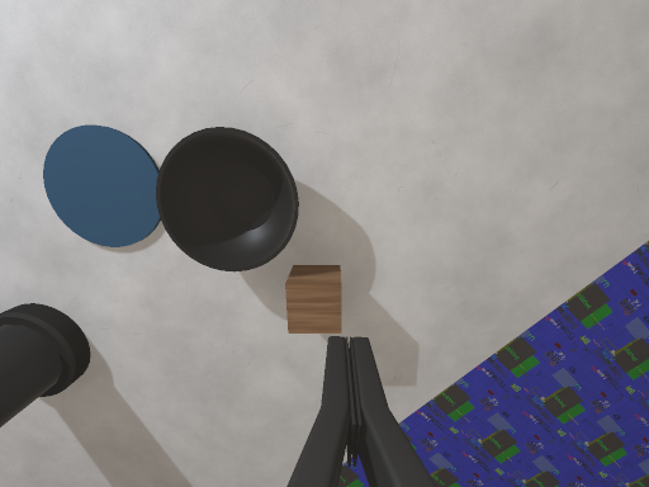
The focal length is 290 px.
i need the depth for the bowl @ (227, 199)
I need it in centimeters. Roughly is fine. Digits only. 24
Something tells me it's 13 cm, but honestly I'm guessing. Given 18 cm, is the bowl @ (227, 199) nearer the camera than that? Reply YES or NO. NO
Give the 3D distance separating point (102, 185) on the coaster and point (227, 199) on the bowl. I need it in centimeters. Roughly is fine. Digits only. 10
